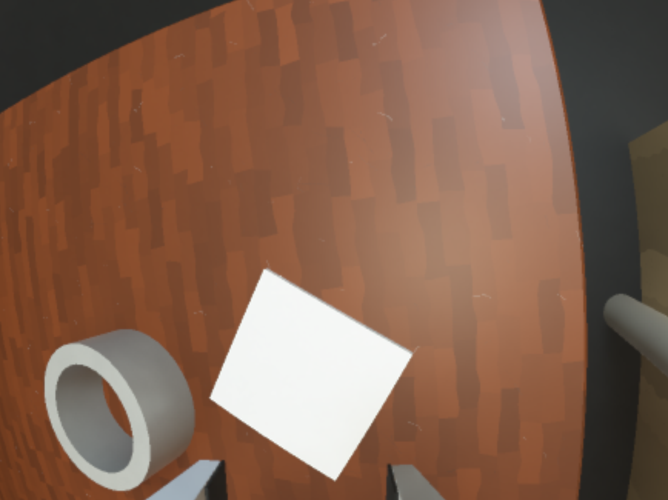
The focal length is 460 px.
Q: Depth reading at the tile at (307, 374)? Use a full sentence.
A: The distance from the camera to the tile at (307, 374) is 0.248 meters.
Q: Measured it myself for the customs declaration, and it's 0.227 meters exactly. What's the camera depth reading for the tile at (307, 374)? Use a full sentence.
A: The tile at (307, 374) sits 0.227 meters from the camera.
